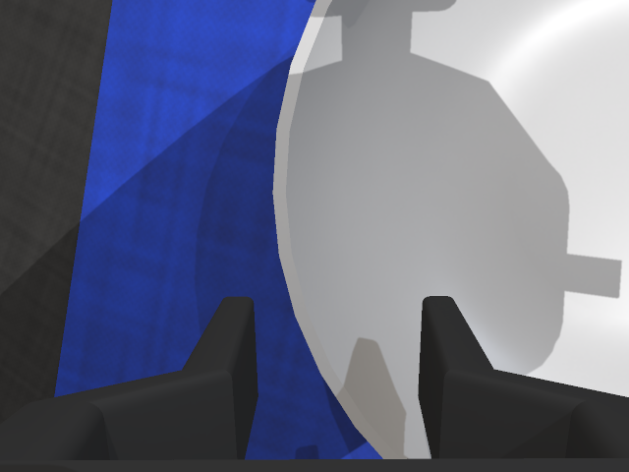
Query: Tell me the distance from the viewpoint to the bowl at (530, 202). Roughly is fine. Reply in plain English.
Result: The bowl at (530, 202) sits about 0.15 meters away.
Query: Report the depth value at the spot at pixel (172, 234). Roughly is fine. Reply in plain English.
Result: Looks like 0.19 meters.
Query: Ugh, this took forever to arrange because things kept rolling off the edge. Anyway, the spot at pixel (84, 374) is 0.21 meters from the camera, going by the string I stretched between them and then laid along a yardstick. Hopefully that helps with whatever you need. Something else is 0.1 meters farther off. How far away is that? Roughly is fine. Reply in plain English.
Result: That comes to 0.31 meters.
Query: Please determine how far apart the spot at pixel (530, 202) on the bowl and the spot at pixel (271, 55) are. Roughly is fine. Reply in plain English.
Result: I get 0.08 meters.
